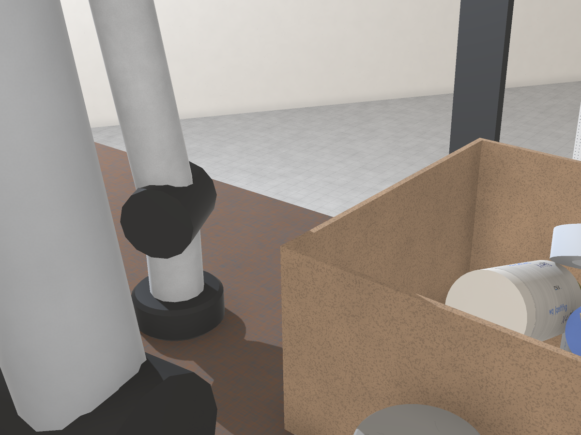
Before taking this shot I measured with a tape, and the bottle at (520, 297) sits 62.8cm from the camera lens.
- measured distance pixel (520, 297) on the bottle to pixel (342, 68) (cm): 361.6
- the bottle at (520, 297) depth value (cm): 62.8
